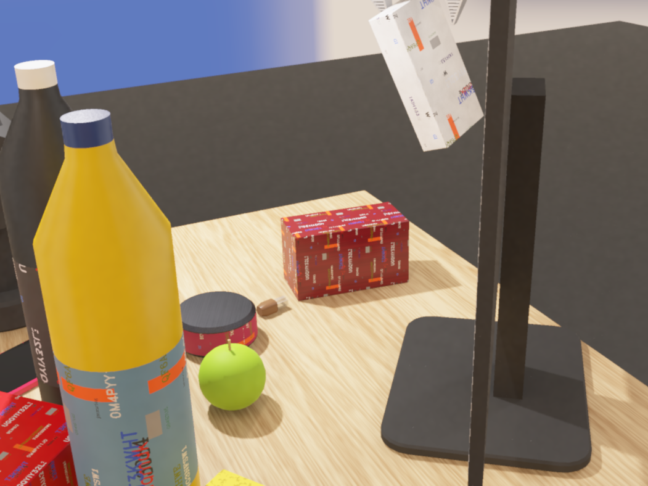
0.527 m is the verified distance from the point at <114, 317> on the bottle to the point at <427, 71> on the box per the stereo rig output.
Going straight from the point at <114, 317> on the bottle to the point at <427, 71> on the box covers 0.527 m.
